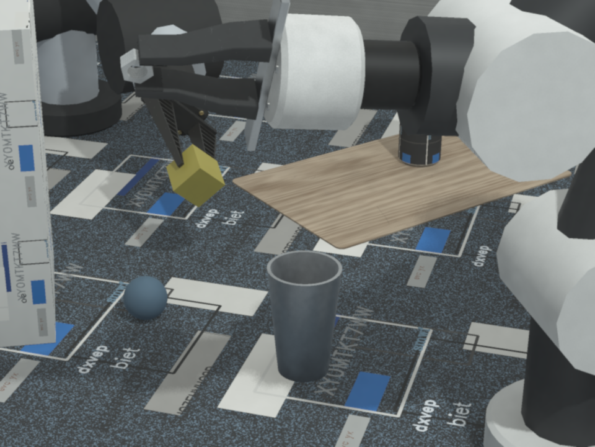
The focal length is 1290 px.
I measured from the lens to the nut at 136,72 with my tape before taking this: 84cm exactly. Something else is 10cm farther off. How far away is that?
94cm.

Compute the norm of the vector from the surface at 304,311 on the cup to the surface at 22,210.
~26.9cm.

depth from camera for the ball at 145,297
~123.5cm.

